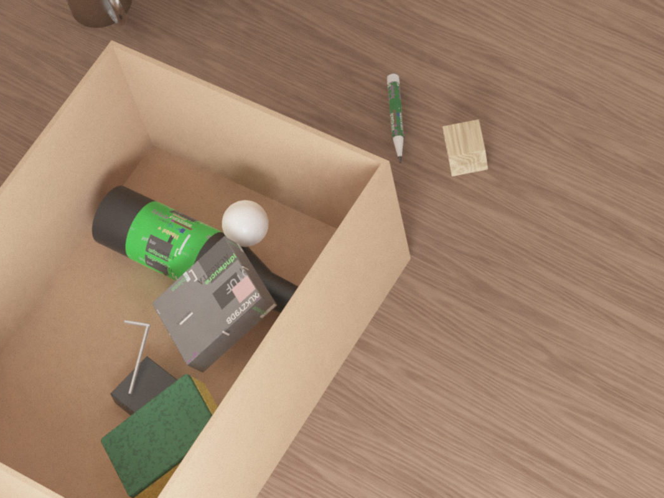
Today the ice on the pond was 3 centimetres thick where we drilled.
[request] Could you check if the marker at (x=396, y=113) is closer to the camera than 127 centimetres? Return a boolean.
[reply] False
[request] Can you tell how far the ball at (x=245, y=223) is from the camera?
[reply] 180 centimetres
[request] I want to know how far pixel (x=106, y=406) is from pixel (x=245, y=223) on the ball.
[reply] 21 centimetres
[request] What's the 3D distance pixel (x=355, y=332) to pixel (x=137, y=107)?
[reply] 31 centimetres
